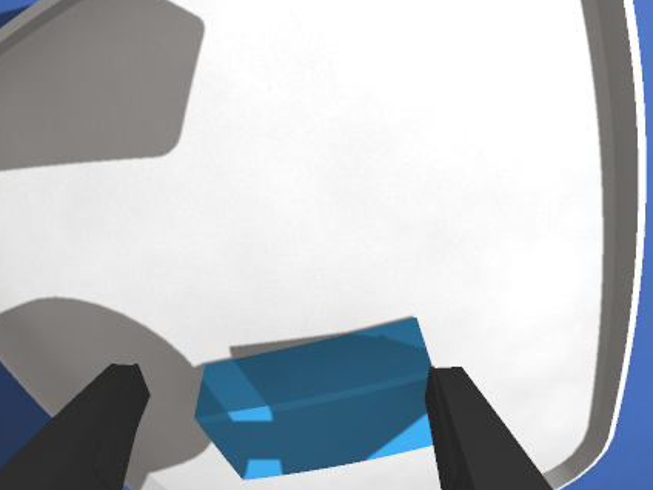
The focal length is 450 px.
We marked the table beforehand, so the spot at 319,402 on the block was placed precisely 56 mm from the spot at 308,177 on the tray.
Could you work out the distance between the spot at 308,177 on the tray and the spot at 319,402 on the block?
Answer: 56 mm.
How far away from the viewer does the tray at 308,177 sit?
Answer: 105 mm.
